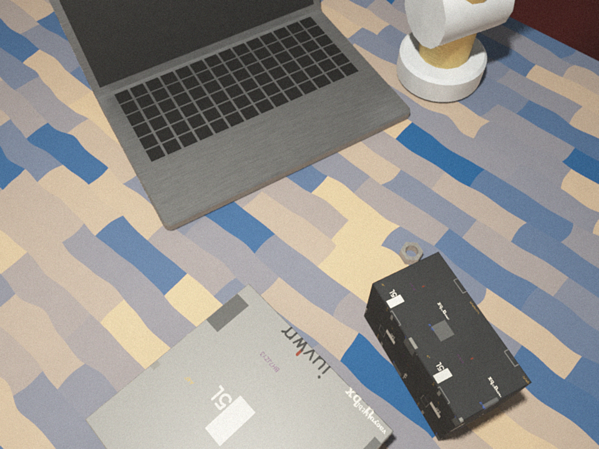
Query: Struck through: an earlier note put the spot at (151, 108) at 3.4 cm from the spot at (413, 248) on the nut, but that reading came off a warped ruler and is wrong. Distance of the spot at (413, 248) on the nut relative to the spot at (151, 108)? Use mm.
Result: ~329mm
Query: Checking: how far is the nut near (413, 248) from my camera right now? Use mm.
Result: ~544mm
